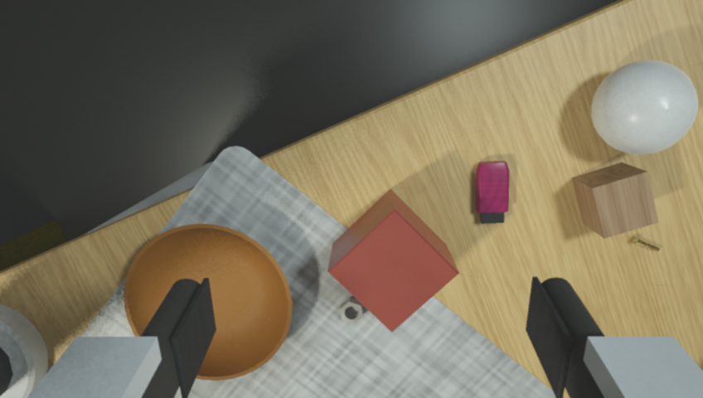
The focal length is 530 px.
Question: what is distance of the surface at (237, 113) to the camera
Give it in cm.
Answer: 102.9 cm

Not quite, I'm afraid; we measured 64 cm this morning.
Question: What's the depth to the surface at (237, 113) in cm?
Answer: 64 cm

